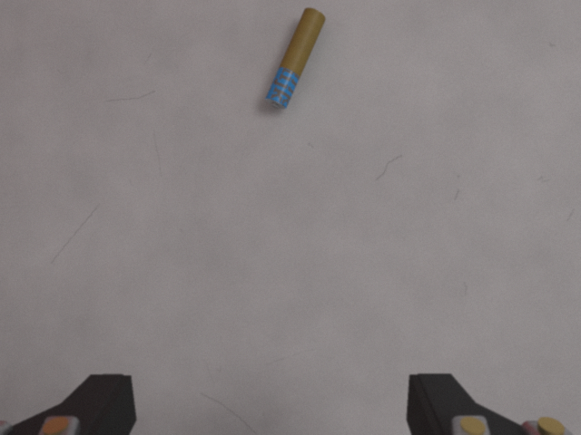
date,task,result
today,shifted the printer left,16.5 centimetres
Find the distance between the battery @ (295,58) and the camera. 19.1 centimetres.
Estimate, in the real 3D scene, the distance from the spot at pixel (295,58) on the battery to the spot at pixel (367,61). 3.2 centimetres.
